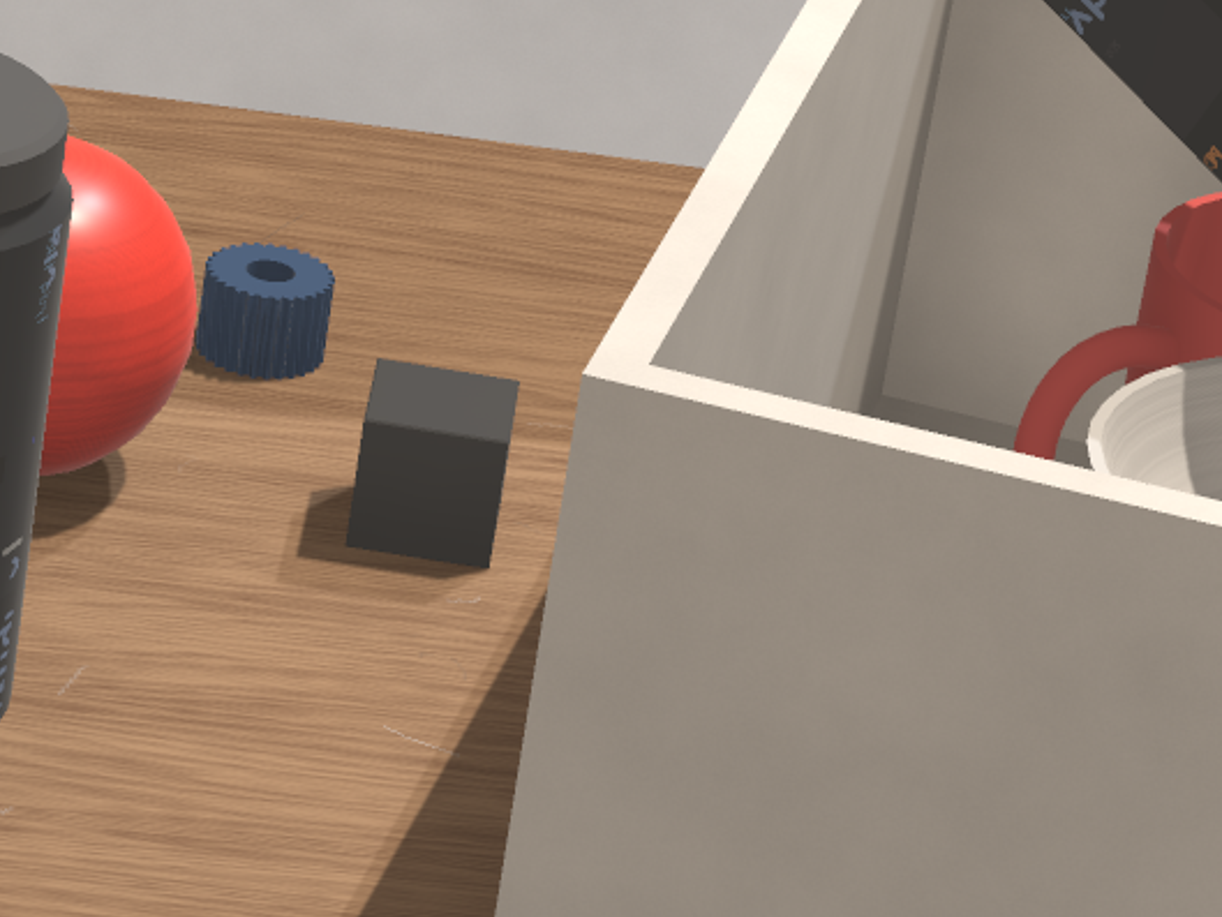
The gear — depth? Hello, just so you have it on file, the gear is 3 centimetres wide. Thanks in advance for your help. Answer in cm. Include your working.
True size = 3.0 cm (as stated)
Edges: (202, 302), (328, 320)
Apparent size = √((328 - 202)² + (320 - 302)²) = 127 px
Focal length ≈ 7280 px
Depth = focal length · true size / apparent size = 7280 · 3.0 / 127 = 172.0 cm
